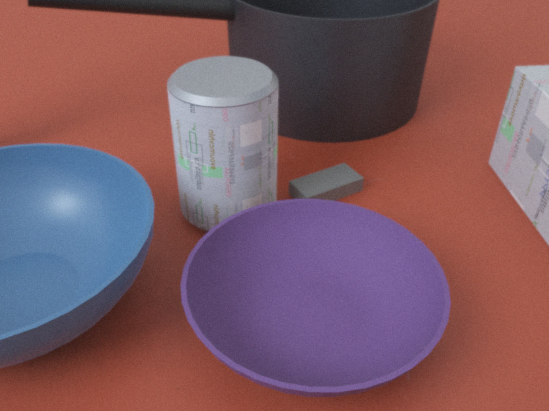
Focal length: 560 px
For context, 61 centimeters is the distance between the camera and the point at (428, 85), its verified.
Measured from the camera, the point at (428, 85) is 61 centimeters away.
